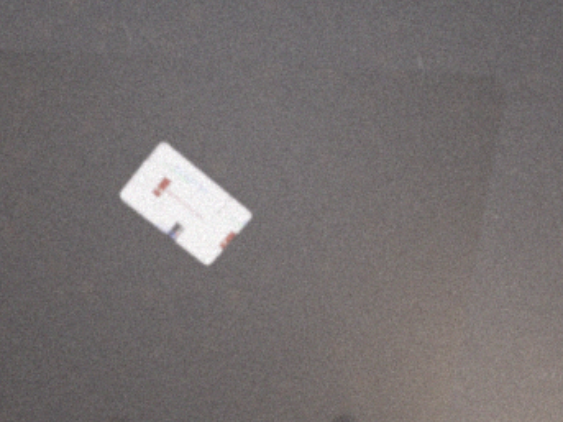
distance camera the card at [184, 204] 16.2 inches
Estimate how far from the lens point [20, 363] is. 17.6 inches
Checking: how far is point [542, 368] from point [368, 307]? 6.3 inches
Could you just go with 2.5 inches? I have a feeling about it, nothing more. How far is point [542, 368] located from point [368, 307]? 6.3 inches
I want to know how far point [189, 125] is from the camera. 15.6 inches
